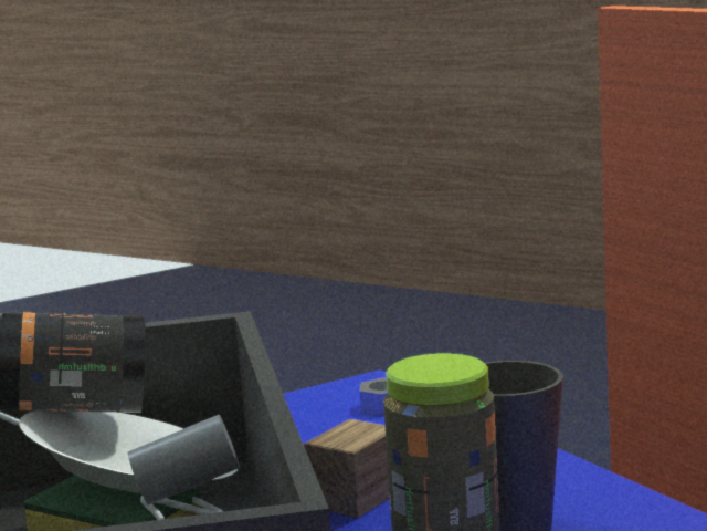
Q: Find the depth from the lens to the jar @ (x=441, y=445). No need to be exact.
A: About 0.9 m.
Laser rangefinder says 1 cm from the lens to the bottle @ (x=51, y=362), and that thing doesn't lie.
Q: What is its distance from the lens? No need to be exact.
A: That 1 cm doesn't fit this picture. I'd estimate 1.01 m.
